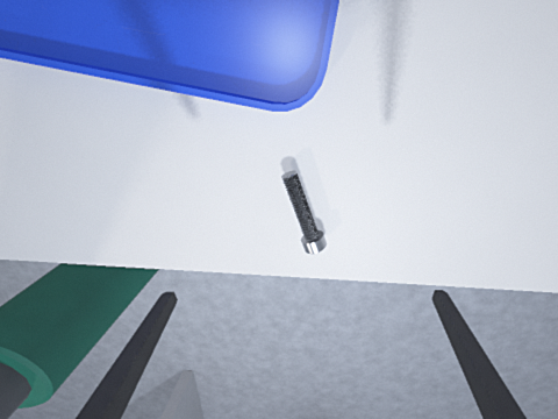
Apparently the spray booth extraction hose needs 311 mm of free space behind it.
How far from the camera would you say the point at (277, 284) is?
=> approximately 1328 mm
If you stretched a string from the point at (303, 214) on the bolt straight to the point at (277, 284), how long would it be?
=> approximately 1220 mm
